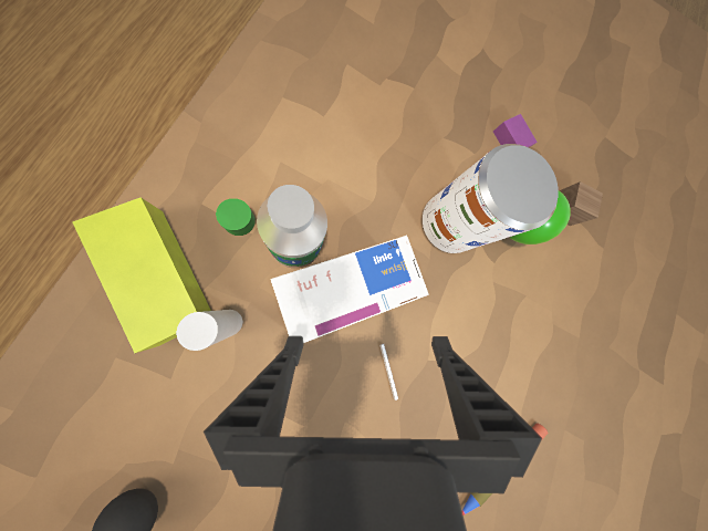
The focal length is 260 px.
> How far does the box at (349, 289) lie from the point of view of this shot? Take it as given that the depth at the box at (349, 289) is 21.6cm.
21.6cm
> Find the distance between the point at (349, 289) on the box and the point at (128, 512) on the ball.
about 23.8cm
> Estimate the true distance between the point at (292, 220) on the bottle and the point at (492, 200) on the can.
about 15.5cm
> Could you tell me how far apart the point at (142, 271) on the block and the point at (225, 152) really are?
about 14.8cm
